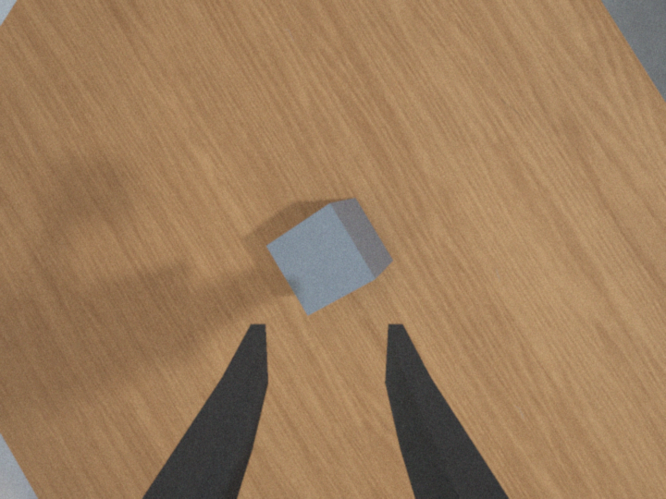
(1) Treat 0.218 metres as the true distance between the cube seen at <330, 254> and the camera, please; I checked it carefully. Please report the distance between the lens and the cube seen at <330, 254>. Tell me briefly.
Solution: 0.218 metres from the camera.
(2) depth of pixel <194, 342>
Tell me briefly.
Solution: Depth: 0.328 metres.
